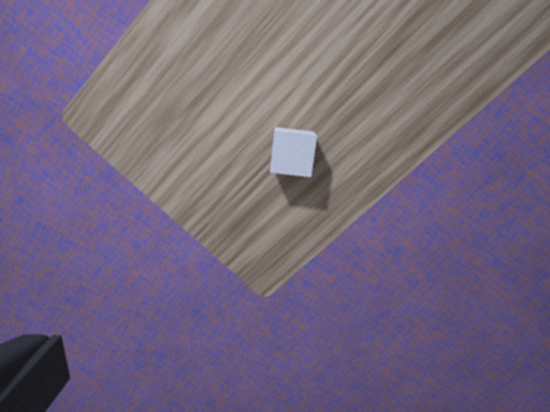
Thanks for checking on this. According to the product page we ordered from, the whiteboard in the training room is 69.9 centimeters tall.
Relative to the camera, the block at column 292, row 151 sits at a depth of 24 centimeters.
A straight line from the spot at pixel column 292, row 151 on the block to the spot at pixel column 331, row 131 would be 4.2 centimeters long.
